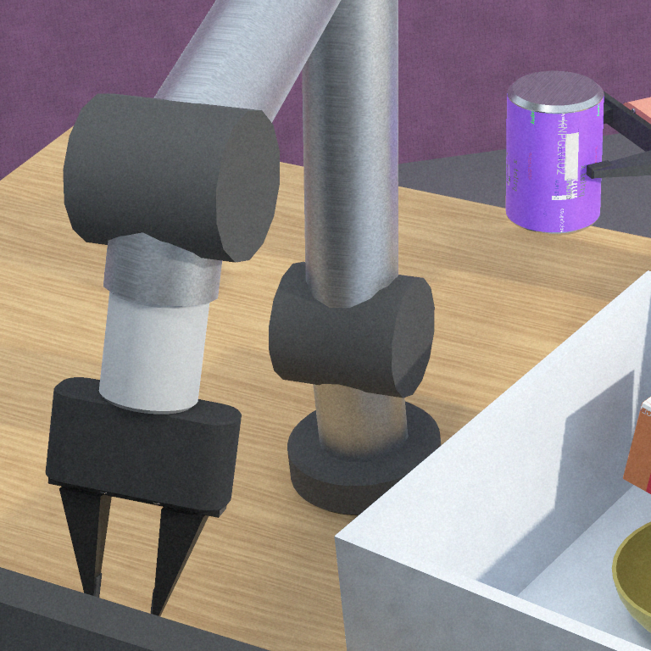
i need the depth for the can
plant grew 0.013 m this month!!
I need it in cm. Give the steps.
Real size ≈ 7.3 cm
Edges: (506, 152), (601, 154)
Apparent size = √((601 − 506)² + (154 − 152)²) = 95 px
Focal length ≈ 2410 px
Distance from the camera = focal length × real size / apparent size = 2410 × 7.3 / 95 = 185.2 cm
